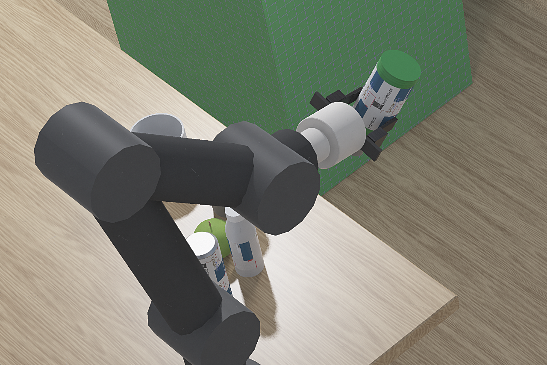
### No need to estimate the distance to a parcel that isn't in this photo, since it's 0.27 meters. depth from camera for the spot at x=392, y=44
Approx. 4.03 meters.

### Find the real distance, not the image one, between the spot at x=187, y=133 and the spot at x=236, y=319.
Approx. 0.64 meters.

